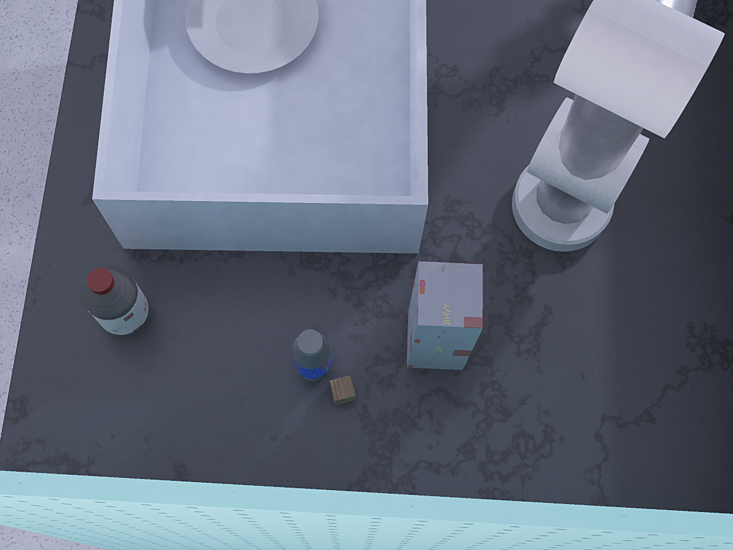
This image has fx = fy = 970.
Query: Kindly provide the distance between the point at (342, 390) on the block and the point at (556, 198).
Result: About 367 millimeters.
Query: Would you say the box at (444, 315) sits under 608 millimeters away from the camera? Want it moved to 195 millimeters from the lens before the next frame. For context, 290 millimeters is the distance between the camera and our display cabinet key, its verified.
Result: No.
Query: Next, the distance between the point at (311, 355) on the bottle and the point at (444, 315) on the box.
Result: About 181 millimeters.
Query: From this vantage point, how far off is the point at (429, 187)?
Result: About 1356 millimeters.
